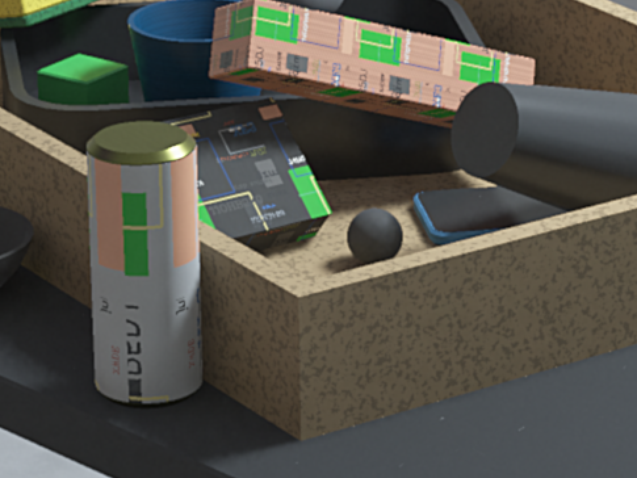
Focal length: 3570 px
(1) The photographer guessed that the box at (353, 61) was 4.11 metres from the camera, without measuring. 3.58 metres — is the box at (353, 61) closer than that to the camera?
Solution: yes
